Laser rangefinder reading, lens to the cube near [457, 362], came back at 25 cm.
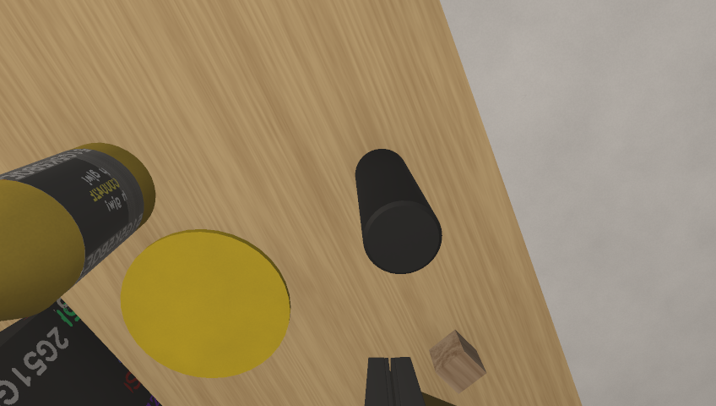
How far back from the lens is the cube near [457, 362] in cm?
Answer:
25 cm.
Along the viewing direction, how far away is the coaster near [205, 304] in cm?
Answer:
25.1 cm.
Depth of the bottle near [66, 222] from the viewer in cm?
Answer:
16.1 cm.
